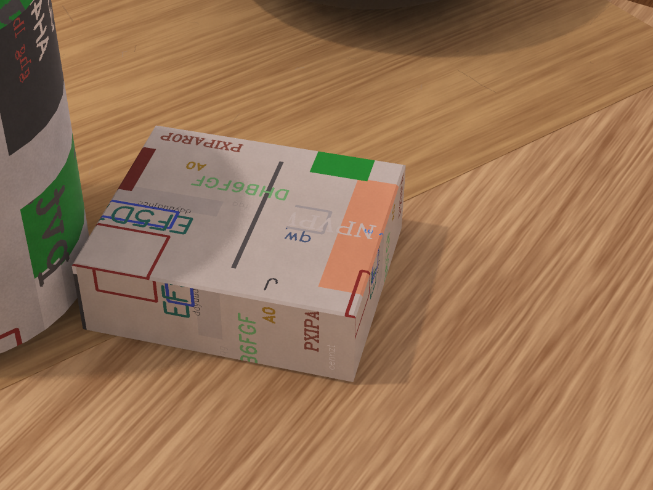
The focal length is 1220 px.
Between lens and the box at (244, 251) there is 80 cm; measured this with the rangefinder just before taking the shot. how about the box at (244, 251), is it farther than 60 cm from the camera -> Yes
